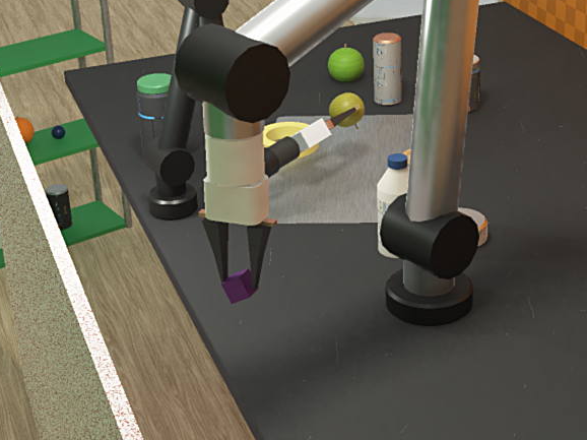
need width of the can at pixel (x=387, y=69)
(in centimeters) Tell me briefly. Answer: For the can at pixel (x=387, y=69), the width is 5 cm.
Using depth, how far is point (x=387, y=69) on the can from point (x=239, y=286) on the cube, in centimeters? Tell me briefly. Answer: Between point (x=387, y=69) on the can and point (x=239, y=286) on the cube, the distance is 100 cm.
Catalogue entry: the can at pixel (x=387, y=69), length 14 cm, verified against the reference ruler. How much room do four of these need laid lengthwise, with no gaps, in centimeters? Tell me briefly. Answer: It works out to 56 cm.
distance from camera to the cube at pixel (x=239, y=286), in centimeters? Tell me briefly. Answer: The camera is separated from the cube at pixel (x=239, y=286) by 161 cm.
